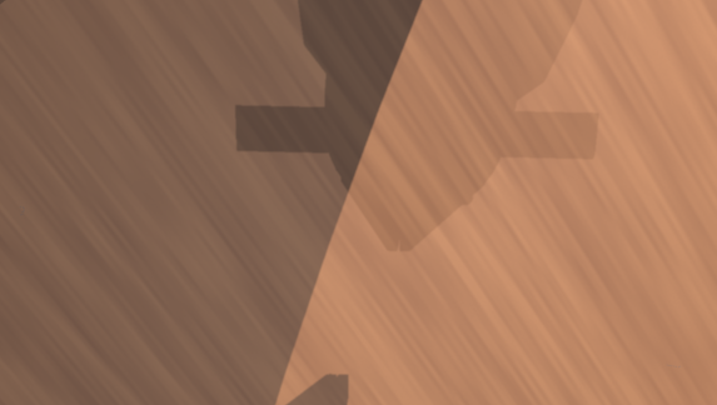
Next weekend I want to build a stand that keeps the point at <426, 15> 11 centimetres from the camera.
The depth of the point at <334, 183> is 20.3 centimetres.
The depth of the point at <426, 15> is 18.7 centimetres.
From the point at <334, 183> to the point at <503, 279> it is 8 centimetres.
